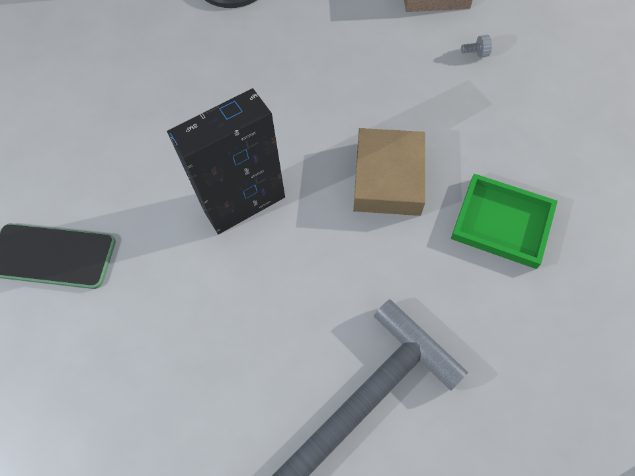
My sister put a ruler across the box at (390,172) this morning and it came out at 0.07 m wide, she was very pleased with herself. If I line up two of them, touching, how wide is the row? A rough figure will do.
0.14 m.

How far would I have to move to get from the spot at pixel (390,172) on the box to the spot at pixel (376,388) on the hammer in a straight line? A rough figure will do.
~0.22 m.

